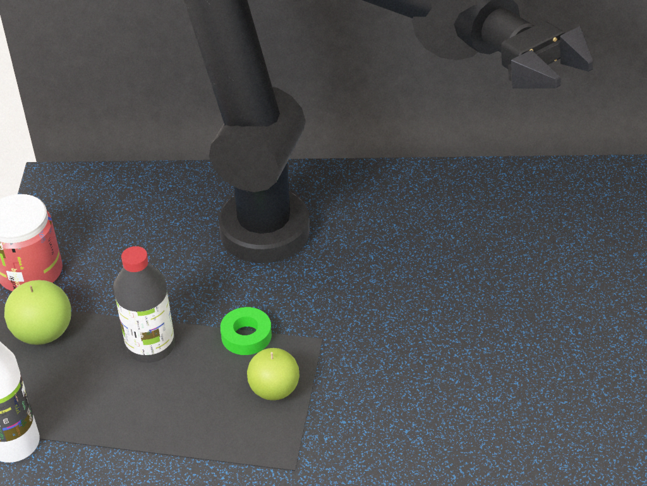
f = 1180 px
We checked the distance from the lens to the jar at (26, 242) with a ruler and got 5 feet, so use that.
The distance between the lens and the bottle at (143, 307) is 5 feet.
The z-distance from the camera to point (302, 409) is 5 feet.
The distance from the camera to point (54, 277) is 5 feet.
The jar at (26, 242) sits 5 feet from the camera.
